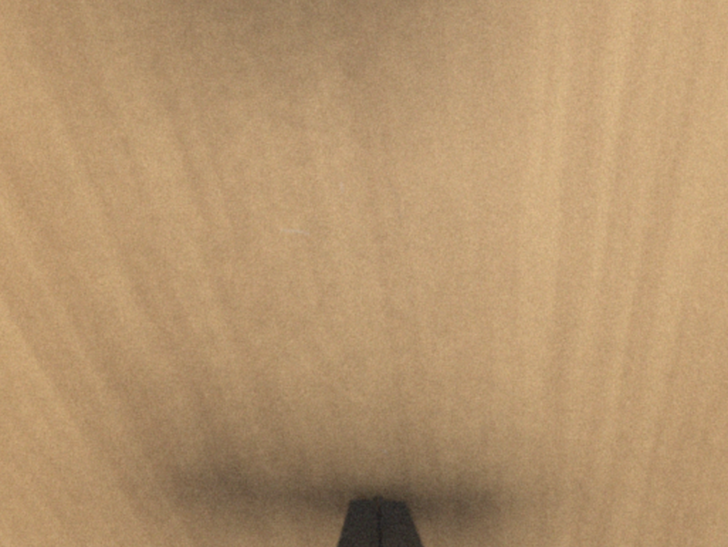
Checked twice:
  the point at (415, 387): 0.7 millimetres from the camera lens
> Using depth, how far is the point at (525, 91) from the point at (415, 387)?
Approx. 68 millimetres
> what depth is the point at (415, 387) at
It looks closer to 117 millimetres, so I'd double-check that 0.7 millimetres.
